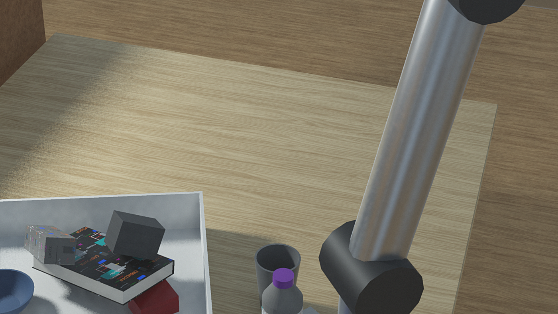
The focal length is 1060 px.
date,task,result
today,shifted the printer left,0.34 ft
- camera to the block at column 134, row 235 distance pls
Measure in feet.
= 5.2
